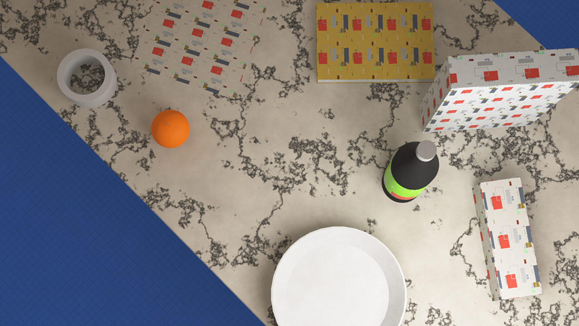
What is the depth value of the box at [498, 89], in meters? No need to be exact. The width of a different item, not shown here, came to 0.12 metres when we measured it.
1.4
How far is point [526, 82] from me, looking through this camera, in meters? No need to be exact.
1.4
